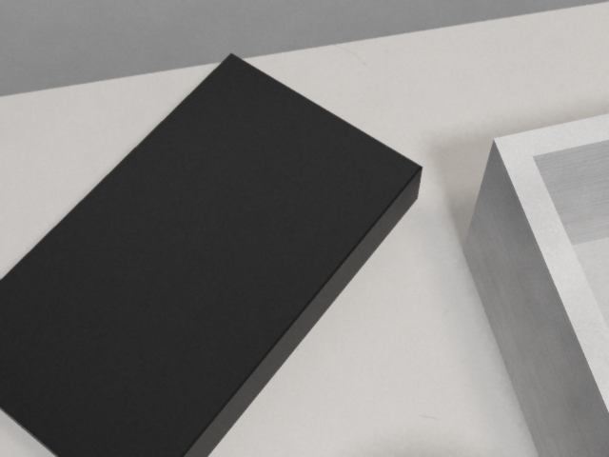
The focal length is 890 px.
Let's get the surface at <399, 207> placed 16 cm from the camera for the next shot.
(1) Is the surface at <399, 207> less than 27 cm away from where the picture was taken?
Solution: No.
